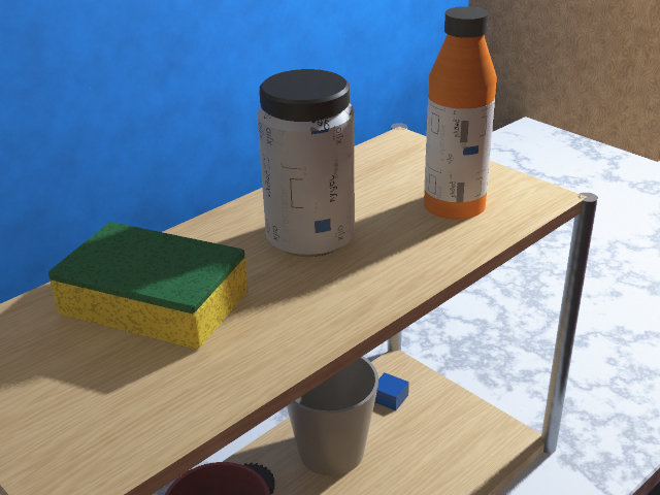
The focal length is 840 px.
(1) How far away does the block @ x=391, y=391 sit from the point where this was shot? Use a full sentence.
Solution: The camera sees the block @ x=391, y=391 at a depth of 85 cm.
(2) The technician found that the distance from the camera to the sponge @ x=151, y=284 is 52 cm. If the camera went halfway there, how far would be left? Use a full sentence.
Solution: Going by the figure you gave, it's 26 cm.
